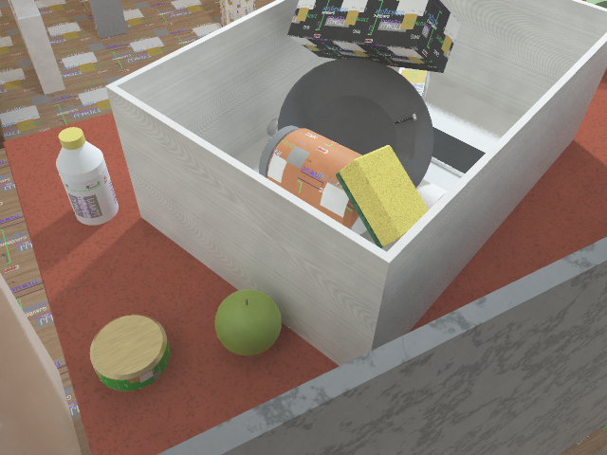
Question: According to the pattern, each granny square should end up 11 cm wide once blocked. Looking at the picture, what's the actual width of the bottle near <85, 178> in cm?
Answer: 6 cm

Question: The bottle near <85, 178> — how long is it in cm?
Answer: 14 cm

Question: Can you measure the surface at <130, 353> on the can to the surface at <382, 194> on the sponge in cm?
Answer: 33 cm

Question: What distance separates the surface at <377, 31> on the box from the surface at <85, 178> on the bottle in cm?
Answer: 42 cm

